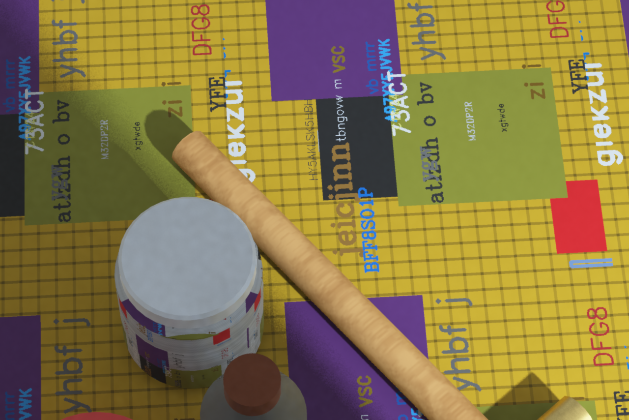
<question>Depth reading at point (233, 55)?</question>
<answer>4.6ft</answer>
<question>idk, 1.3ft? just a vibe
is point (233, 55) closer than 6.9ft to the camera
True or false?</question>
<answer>true</answer>
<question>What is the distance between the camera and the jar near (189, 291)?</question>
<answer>4ft</answer>
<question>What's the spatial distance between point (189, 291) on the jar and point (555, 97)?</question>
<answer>1ft</answer>
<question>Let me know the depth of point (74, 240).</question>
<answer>4.4ft</answer>
